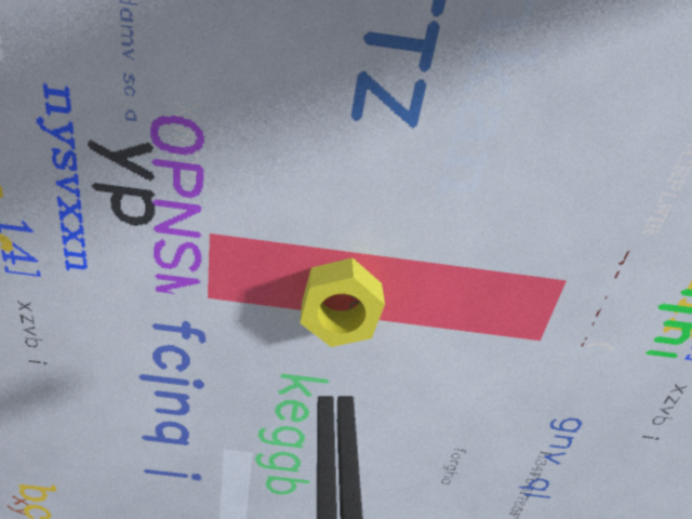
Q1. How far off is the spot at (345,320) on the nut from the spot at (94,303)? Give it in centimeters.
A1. 9.4 cm

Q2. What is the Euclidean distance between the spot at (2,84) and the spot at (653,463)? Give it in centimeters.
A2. 28.7 cm

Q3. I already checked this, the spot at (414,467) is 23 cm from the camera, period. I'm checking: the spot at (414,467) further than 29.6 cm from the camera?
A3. no

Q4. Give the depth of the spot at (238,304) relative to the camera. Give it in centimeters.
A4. 18.6 cm

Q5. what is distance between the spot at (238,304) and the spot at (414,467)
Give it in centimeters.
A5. 11.5 cm

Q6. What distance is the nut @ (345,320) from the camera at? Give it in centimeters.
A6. 18.2 cm

